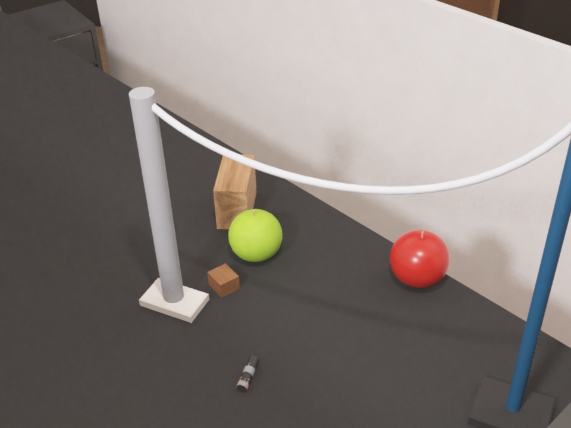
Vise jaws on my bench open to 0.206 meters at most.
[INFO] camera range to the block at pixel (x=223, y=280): 1.094 meters.
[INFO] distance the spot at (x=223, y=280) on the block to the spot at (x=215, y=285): 0.017 meters.
